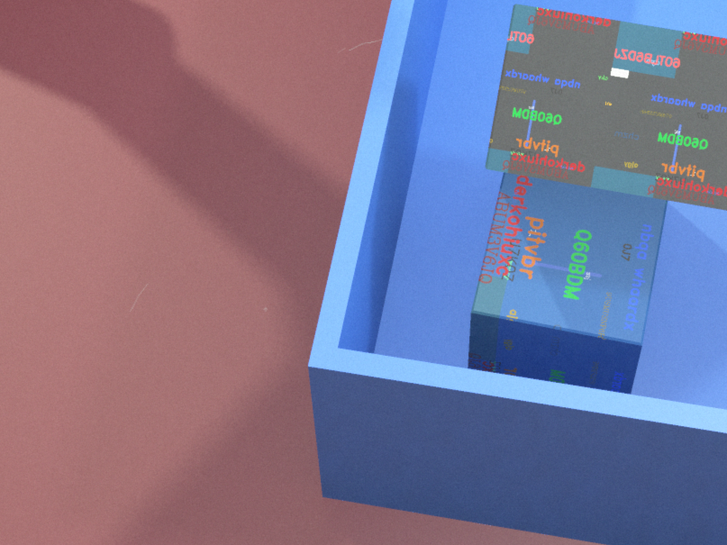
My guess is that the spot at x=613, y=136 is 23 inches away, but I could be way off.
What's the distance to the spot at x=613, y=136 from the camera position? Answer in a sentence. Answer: I'd say 25.8 inches.
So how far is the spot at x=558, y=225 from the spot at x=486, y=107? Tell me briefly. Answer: Close to 5.5 inches.
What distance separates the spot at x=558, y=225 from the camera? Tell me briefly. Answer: Around 28.2 inches.
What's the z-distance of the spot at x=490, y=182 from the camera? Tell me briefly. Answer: Maybe 32.3 inches.
